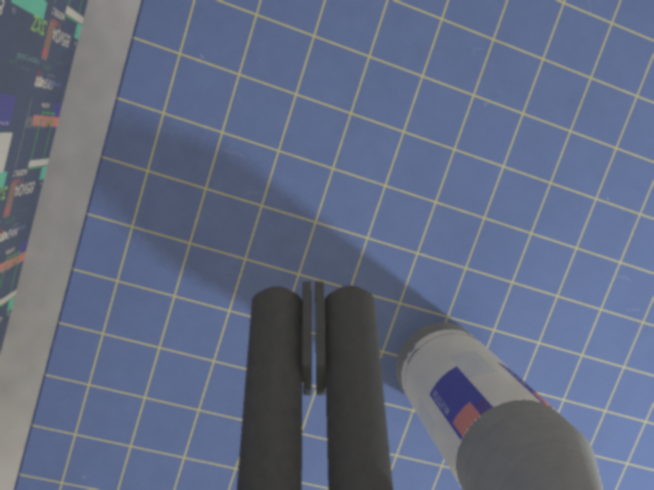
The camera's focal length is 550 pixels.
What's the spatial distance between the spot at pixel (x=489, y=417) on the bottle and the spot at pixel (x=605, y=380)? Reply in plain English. My estimate is 196 millimetres.
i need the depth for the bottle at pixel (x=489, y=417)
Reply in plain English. Close to 266 millimetres.
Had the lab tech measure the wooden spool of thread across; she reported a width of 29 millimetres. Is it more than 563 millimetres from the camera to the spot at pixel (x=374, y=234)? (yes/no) No.
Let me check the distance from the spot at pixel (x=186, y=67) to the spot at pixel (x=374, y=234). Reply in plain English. 157 millimetres or so.
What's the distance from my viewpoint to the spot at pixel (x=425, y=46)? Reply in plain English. Depth: 348 millimetres.
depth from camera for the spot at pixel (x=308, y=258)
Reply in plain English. Somewhere near 364 millimetres.
